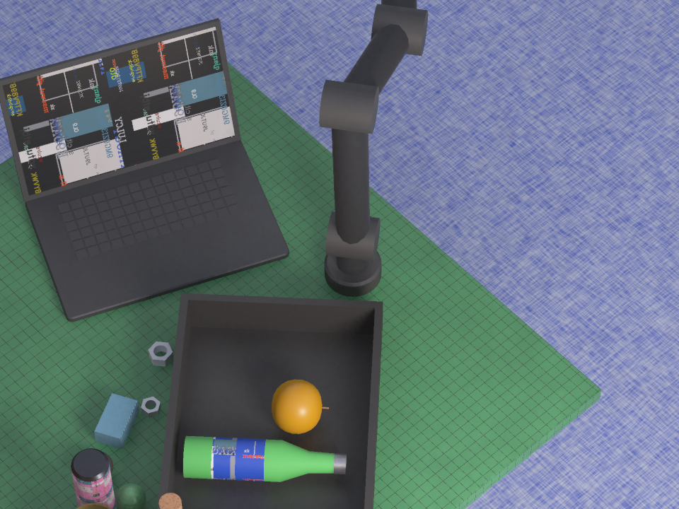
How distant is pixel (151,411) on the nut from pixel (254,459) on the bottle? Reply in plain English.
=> Close to 20 cm.
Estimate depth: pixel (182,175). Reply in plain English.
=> Depth: 374 cm.
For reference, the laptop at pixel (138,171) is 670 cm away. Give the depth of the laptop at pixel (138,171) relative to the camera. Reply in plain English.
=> 670 cm, going by the figure you gave.
